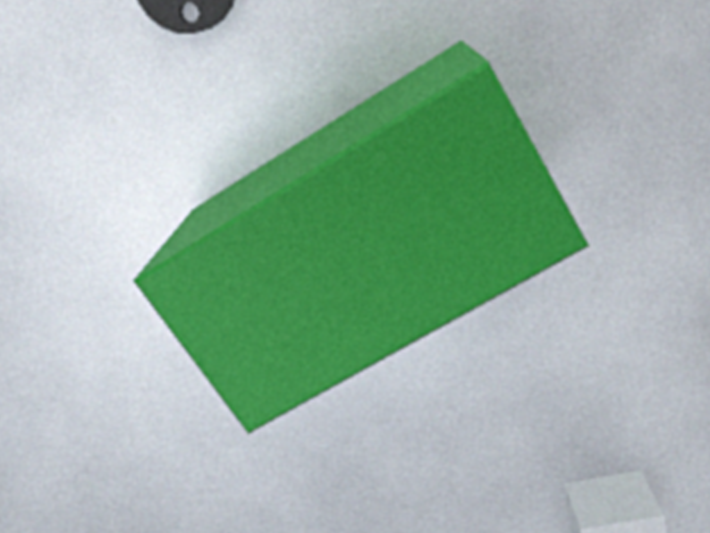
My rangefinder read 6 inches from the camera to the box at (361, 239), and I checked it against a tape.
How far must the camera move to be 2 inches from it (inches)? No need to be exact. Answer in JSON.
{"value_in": 4}
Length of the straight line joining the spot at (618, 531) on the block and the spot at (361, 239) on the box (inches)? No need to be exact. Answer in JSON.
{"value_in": 4}
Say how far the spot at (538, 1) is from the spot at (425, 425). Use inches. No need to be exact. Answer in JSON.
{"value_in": 4}
